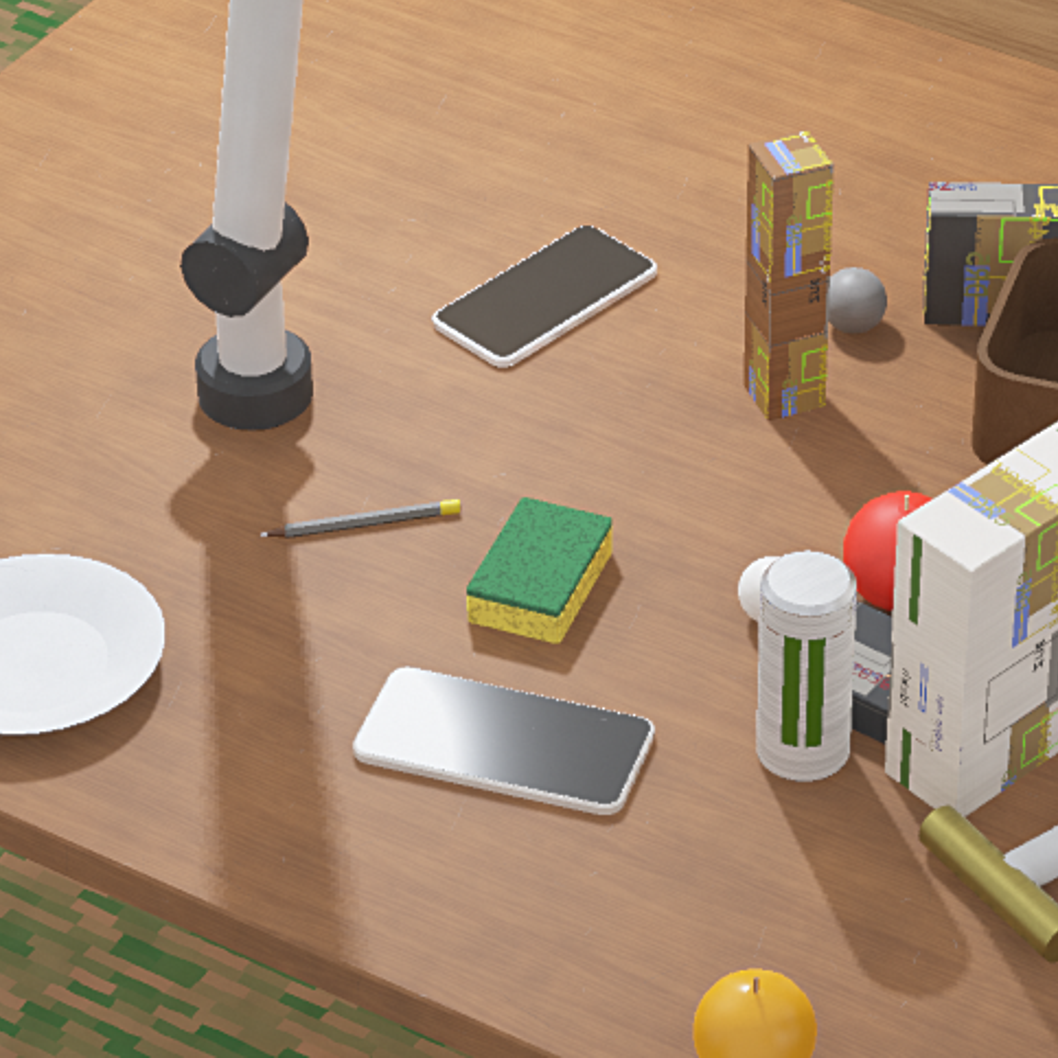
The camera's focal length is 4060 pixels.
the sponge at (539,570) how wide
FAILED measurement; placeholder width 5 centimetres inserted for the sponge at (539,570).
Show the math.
Depth ≈ 239.9 cm
Edges: (494, 543), (585, 595)
Size in the image = sqrt((585 - 494)^2 + (595 - 543)^2) = 105 px
Real size = depth * size in the image / focal length = 239.9 * 105 / 4060 = 6.2 cm
